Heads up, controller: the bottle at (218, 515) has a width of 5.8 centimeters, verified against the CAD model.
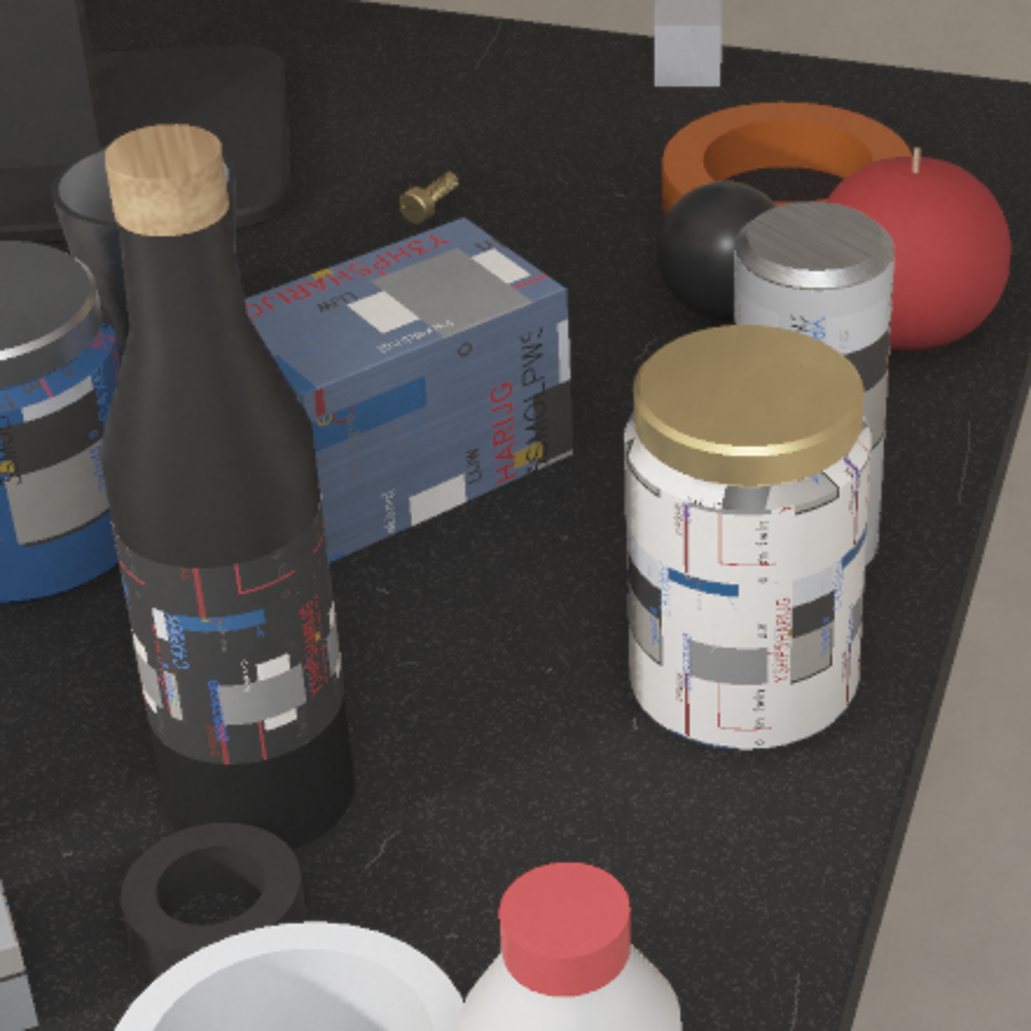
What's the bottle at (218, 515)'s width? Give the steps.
Physical size ≈ 5.8 cm (given)
There's nothing to calculate: the width is 5.8 cm.
